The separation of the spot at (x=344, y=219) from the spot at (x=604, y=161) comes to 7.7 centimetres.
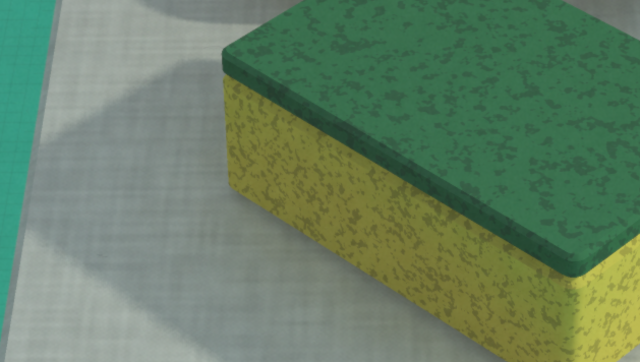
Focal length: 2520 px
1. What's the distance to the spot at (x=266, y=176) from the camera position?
That's 70.6 centimetres.
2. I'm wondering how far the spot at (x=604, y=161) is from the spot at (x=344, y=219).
No need to estimate: it's 7.7 centimetres.
